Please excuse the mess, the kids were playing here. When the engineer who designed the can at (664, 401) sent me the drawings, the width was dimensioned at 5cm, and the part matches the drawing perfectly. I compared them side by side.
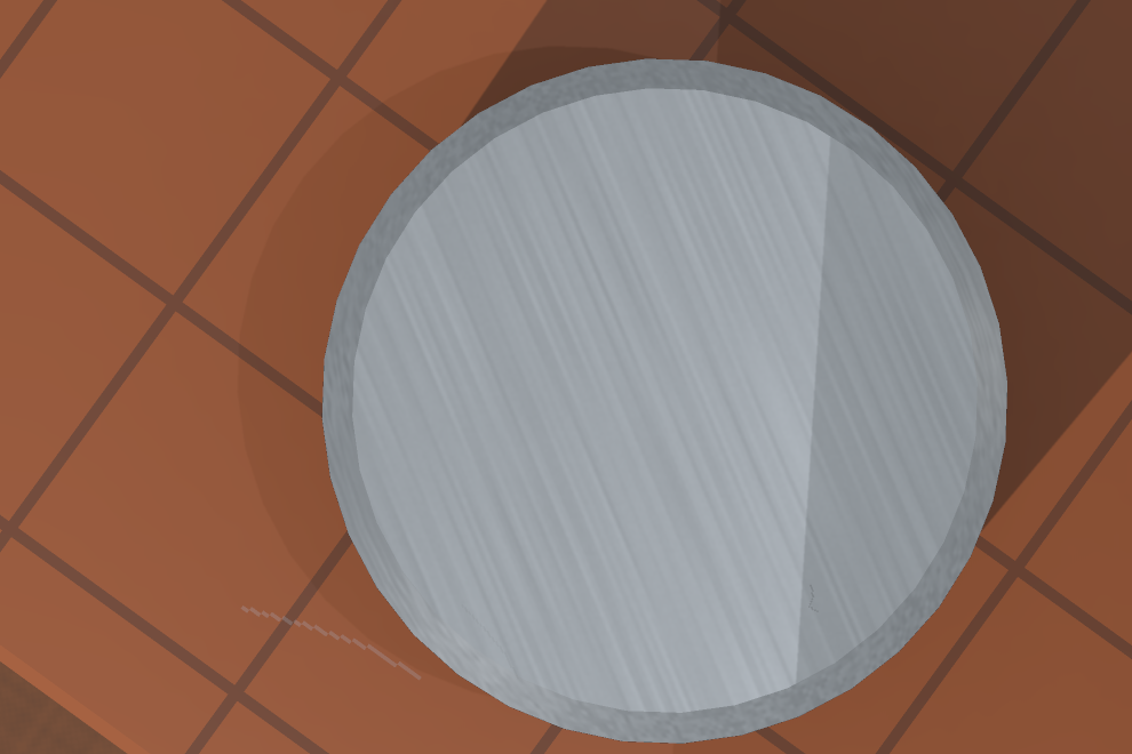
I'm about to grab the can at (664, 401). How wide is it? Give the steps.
Actual span ≈ 5.0 cm (from the question)
Answer: 5.0 cm
